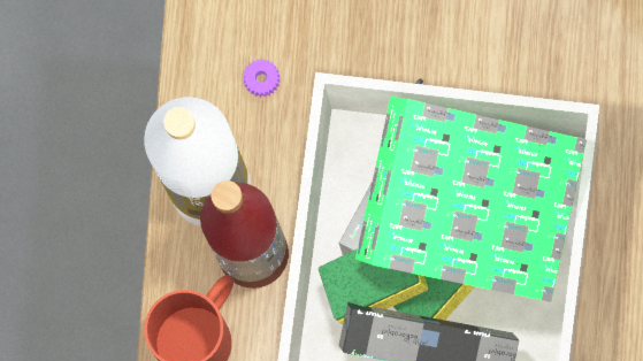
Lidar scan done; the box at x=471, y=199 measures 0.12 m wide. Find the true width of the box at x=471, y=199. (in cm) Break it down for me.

Real span ≈ 12.0 cm (from the question)
So the width is 12.0 cm.
